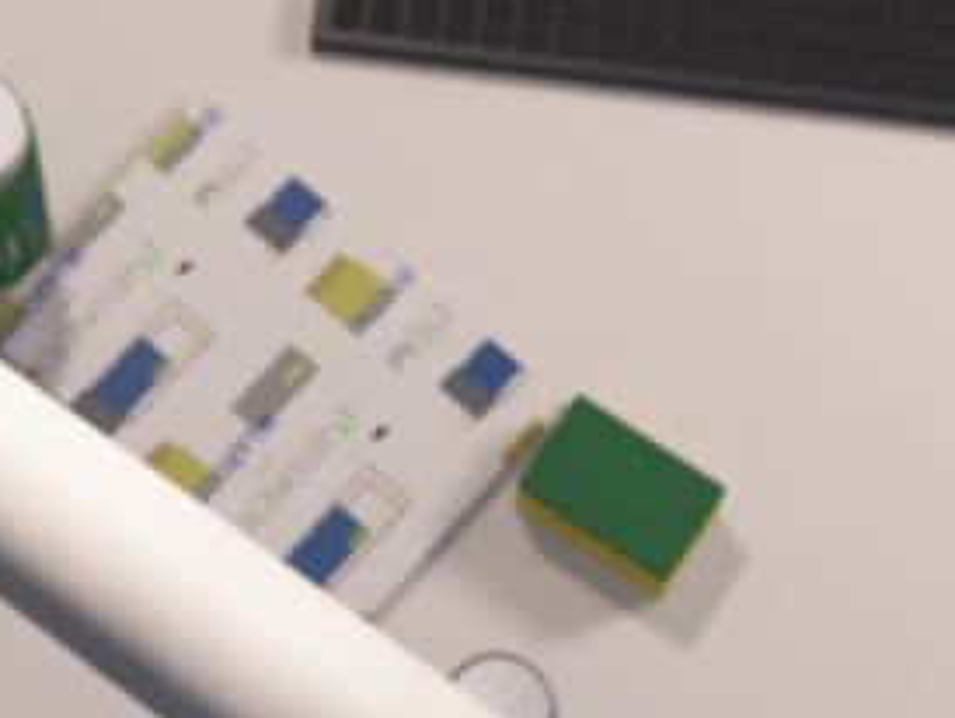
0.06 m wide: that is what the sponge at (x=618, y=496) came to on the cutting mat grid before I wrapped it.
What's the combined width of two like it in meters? 0.12 m
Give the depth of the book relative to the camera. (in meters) 1.83 m
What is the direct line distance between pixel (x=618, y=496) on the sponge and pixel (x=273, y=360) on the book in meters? 0.18 m
